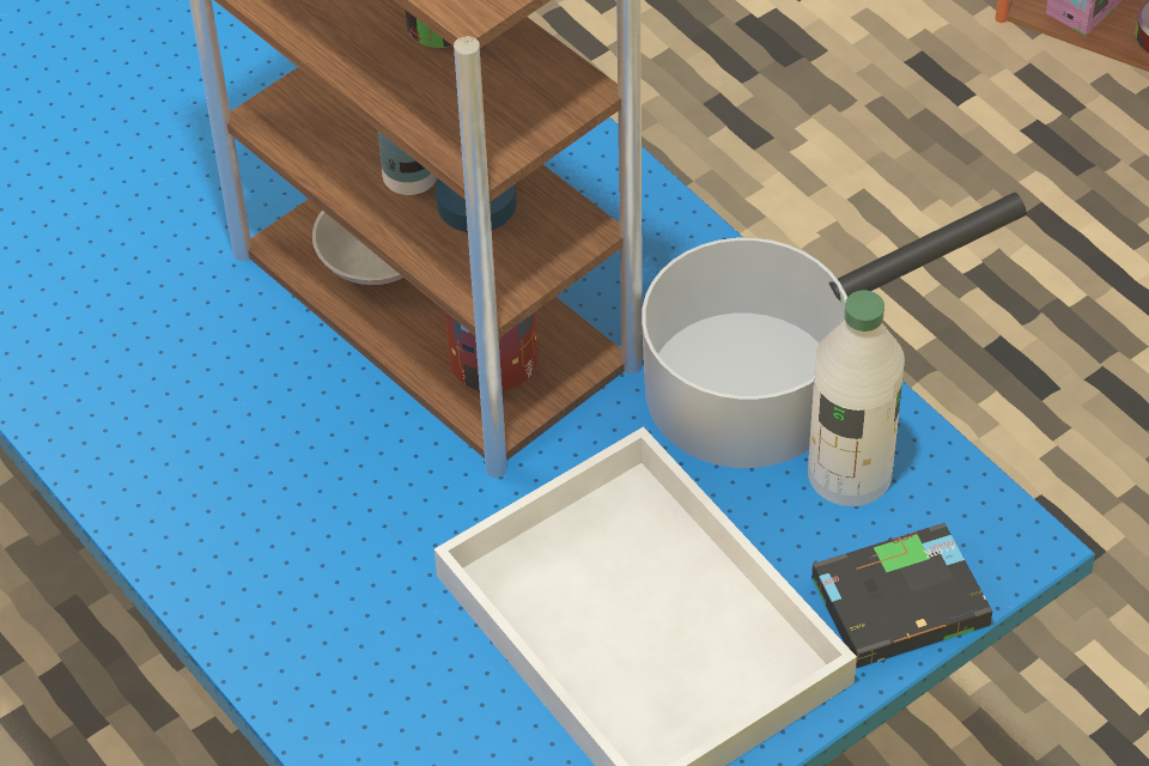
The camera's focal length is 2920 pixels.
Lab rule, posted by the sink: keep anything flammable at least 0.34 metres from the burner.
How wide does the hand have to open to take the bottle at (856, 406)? It's about 0.07 metres across.
